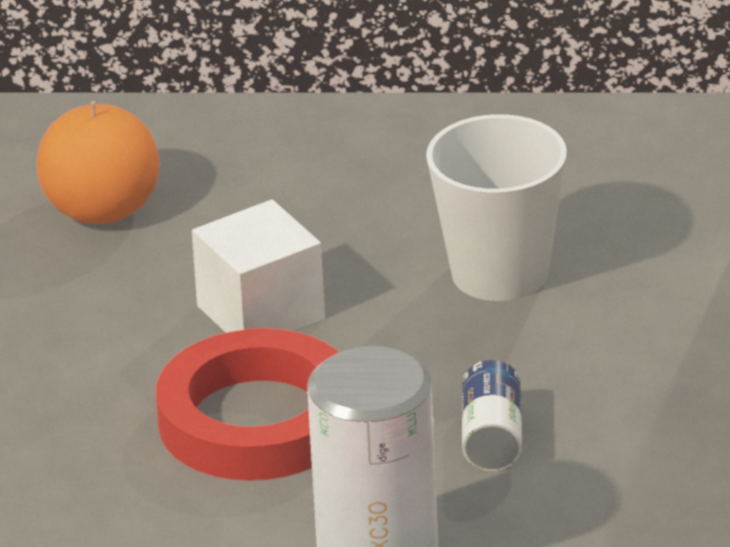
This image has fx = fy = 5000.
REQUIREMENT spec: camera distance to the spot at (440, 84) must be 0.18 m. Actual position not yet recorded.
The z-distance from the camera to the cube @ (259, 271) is 2.87 m.
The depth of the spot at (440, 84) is 3.48 m.
